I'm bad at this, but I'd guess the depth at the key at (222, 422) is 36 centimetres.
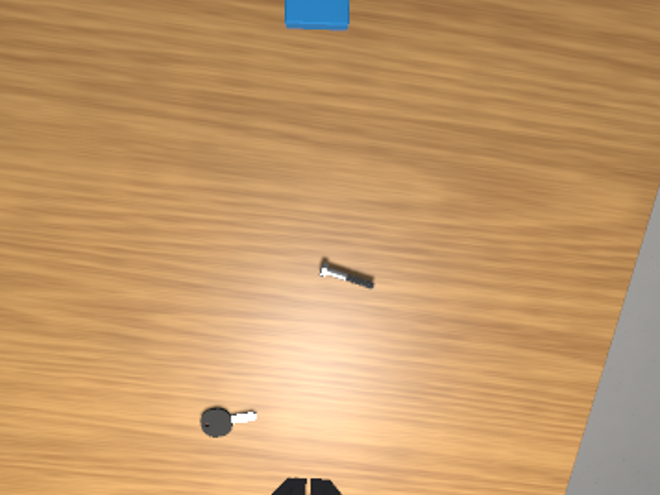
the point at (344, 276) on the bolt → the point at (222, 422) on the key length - 15.8 centimetres
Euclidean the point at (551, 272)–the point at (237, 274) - 23.8 centimetres
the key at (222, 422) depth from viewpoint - 41.7 centimetres
